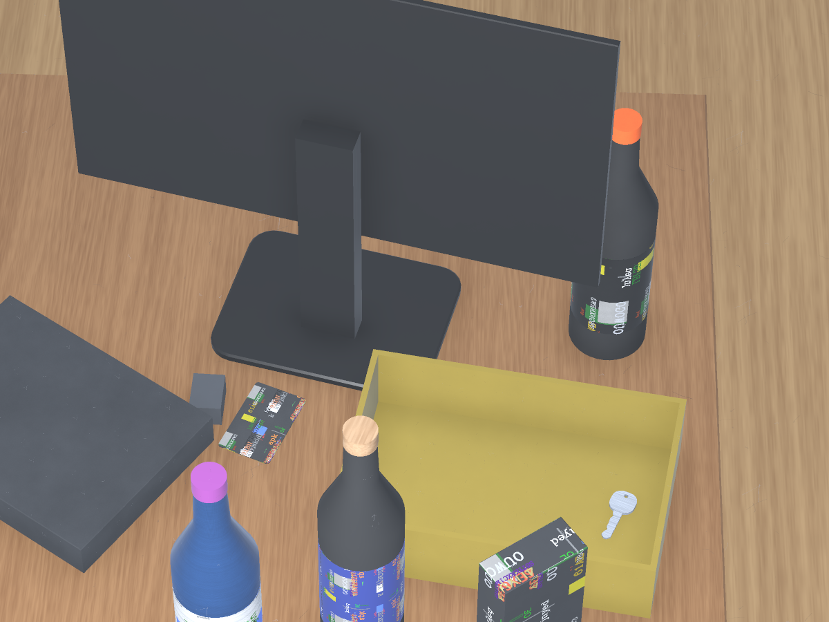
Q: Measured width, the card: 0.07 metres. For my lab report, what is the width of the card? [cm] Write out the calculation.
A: Real size = 7.0 cm (from the question)
Answer: 7.0 cm
